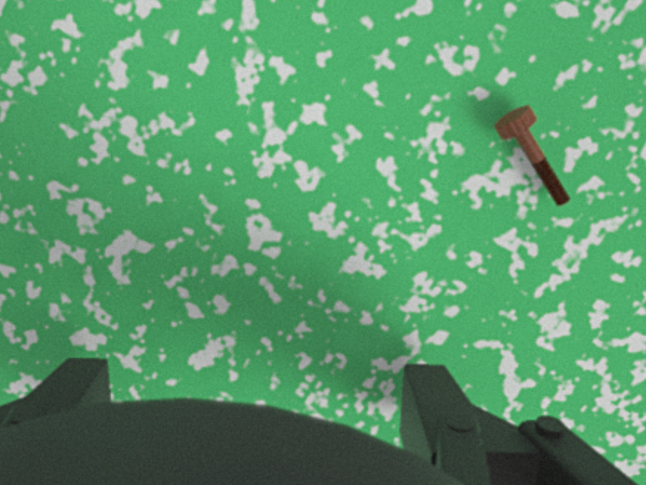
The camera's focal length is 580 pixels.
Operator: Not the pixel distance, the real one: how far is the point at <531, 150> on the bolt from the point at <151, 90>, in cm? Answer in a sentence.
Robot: The distance is about 7.3 cm.
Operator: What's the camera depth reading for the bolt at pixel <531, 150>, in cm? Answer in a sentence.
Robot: Its depth is about 10.8 cm.
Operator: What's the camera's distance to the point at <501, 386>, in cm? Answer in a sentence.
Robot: The point at <501, 386> sits about 13 cm away.
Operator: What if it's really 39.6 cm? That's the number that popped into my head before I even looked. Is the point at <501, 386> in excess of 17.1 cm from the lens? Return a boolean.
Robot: False
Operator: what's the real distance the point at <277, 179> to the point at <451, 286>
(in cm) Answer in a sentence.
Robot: It comes to 4.3 cm.
